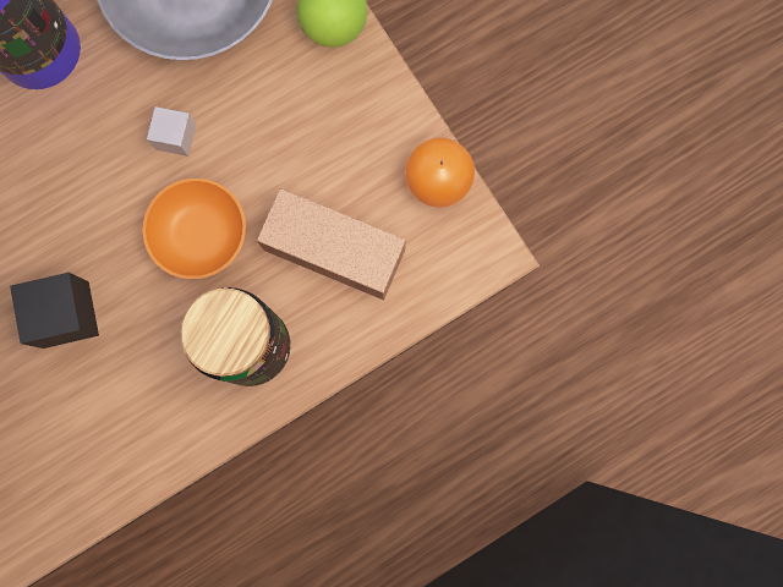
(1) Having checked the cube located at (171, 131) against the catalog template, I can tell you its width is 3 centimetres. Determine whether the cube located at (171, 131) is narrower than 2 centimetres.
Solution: no
